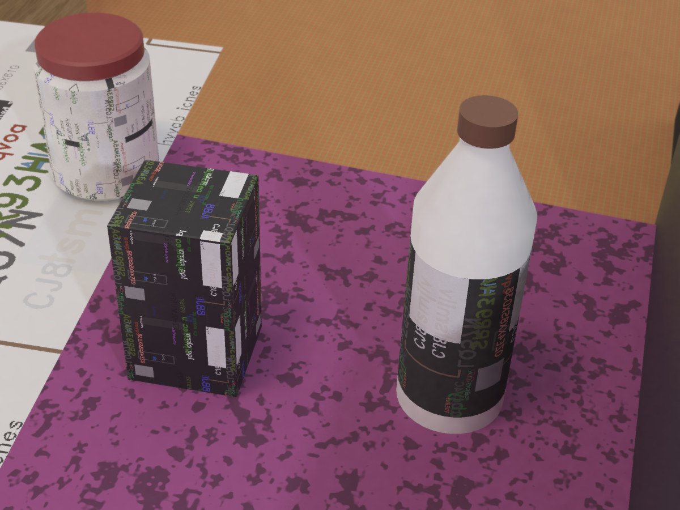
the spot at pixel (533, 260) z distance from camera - 798 mm.
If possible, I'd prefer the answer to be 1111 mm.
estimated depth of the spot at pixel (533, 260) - 798 mm.
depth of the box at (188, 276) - 628 mm.
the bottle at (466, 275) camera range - 588 mm.
